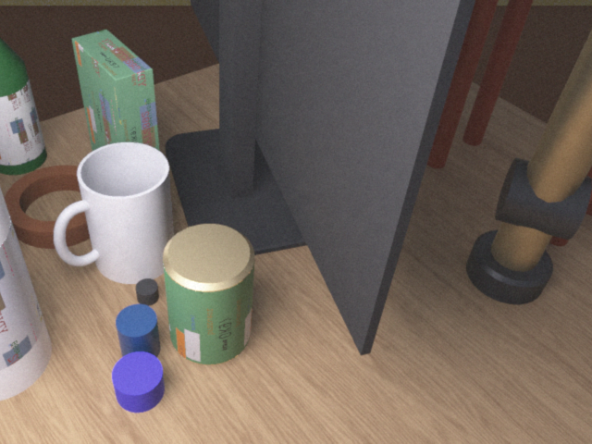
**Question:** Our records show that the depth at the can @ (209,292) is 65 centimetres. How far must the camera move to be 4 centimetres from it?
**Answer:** 61 centimetres

